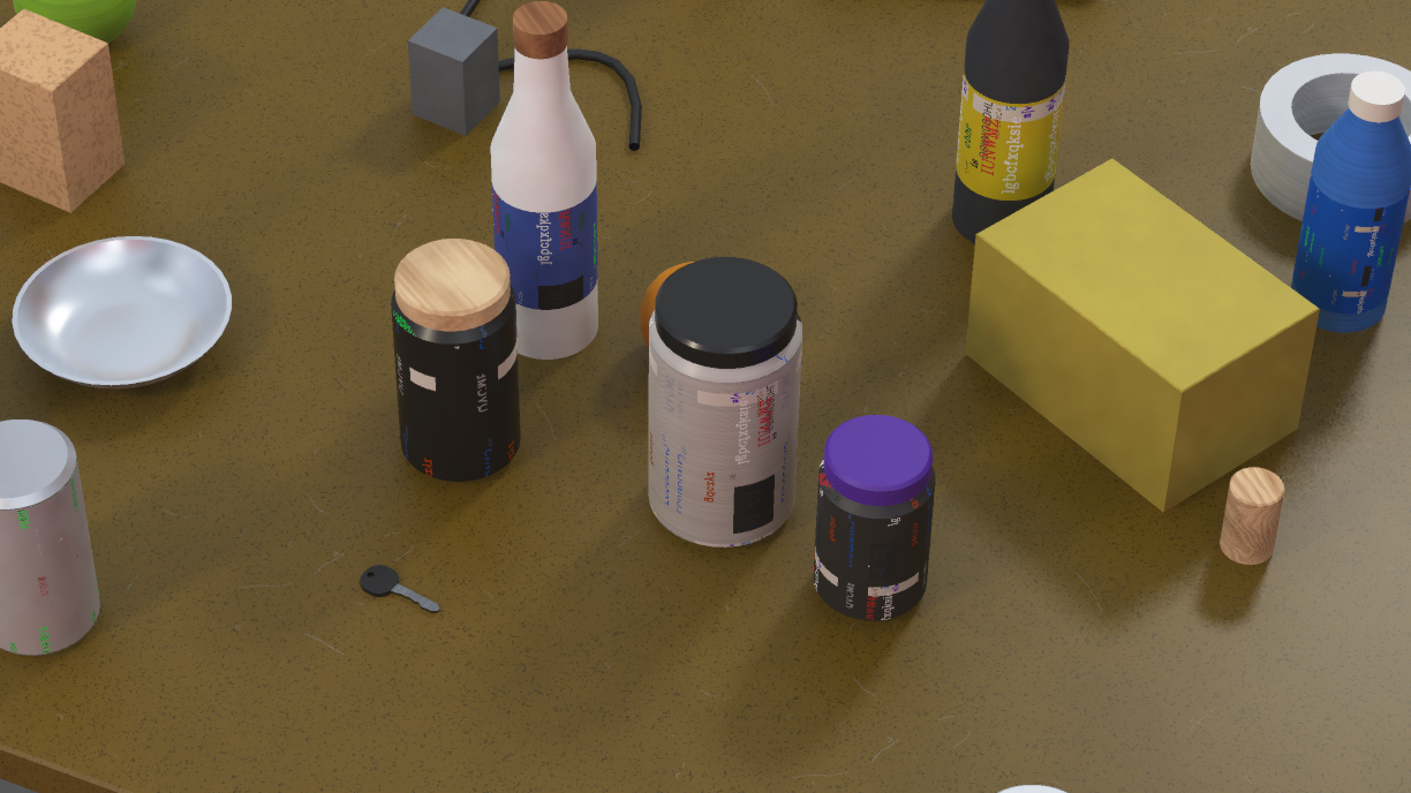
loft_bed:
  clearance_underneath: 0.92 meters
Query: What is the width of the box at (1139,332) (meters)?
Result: 0.14 meters.
